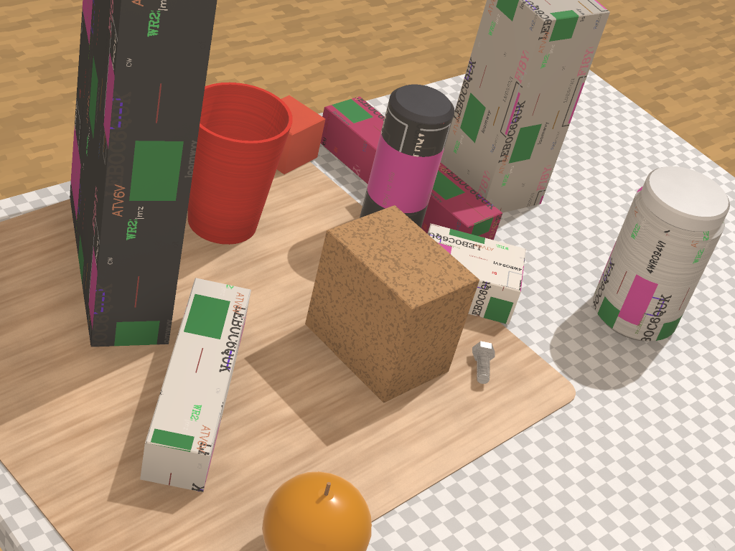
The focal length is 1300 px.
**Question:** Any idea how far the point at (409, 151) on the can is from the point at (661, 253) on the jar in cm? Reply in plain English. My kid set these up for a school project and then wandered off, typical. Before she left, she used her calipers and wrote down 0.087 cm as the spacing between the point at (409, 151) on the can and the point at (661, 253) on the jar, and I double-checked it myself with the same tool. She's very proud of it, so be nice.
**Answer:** 0.087 cm can't be right. It looks like about 21.2 cm.

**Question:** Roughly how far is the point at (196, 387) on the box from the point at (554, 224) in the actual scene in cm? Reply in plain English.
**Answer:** Looks like 42.6 cm.

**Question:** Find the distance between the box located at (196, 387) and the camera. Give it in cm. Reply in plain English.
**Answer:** 88.2 cm from the camera.

